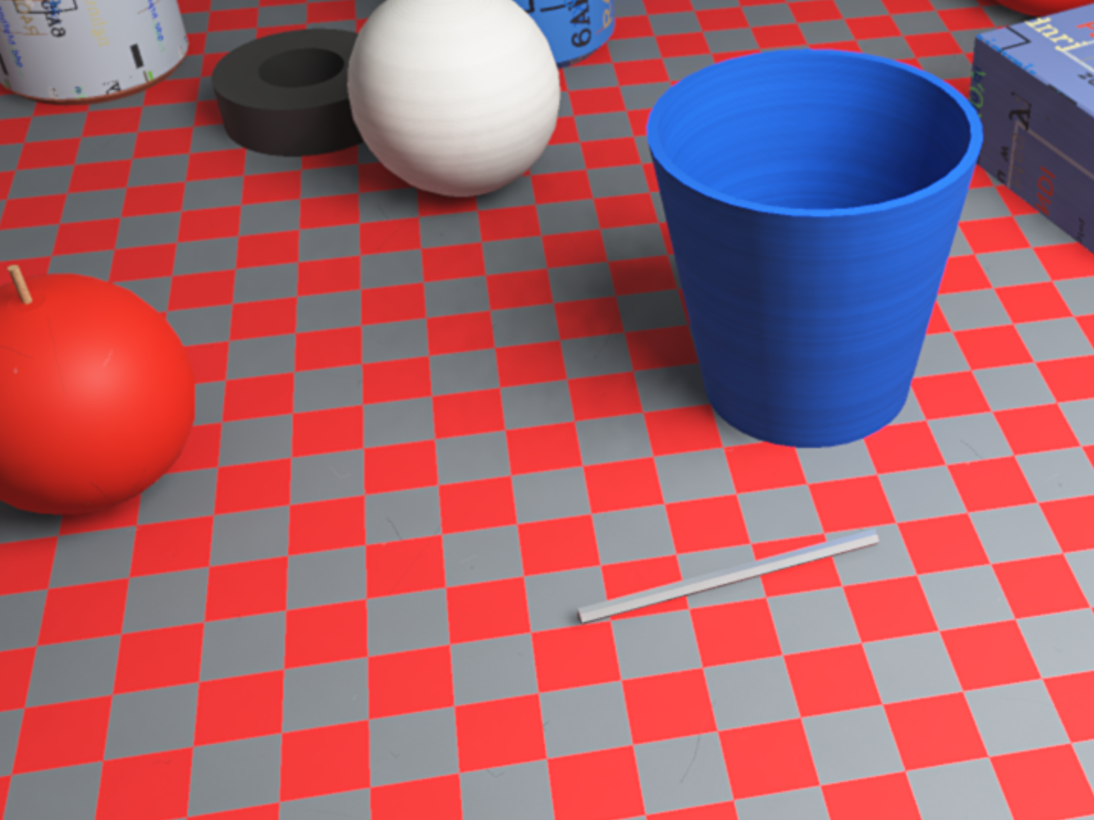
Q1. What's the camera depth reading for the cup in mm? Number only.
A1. 377

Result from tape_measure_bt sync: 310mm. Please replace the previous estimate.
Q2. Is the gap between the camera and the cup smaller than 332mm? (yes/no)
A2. Yes

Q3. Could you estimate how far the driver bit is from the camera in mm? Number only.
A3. 318

